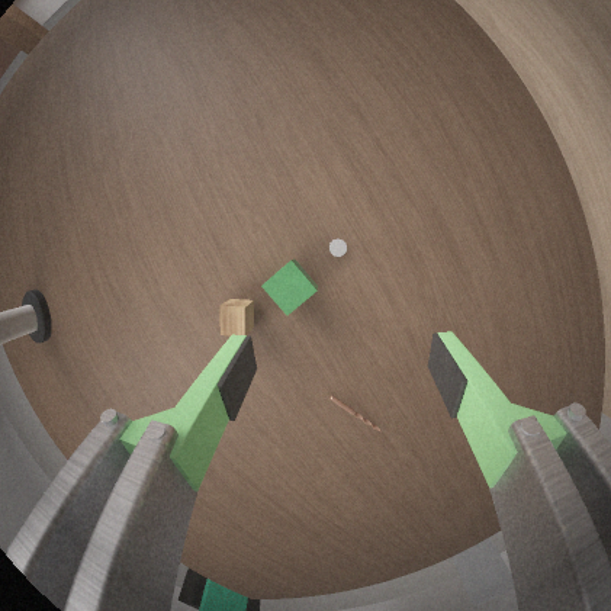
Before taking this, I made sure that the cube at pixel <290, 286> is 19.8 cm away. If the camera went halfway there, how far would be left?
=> 9.9 cm
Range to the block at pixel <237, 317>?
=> 20.5 cm
